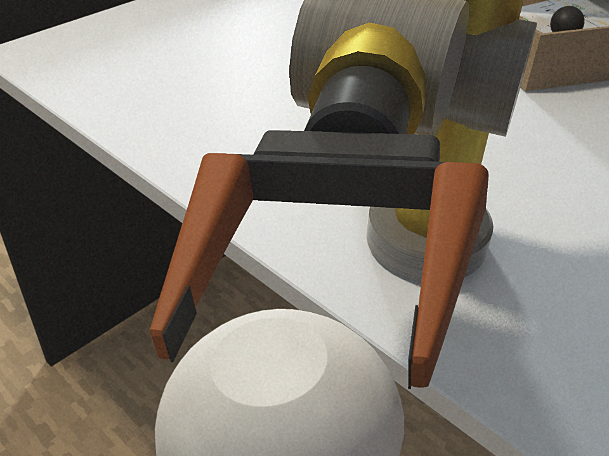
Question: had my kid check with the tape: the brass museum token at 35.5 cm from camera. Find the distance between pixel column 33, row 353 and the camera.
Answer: Around 144.6 cm.

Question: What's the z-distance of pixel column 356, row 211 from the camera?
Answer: 67.2 cm from the camera.

